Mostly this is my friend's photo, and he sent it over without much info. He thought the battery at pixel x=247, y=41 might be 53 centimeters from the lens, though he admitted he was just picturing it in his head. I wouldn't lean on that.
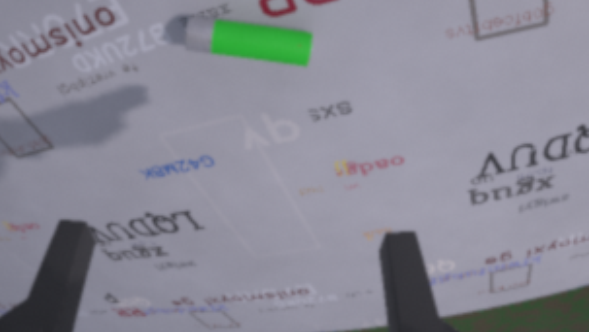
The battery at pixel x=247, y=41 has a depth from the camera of 18 centimeters.
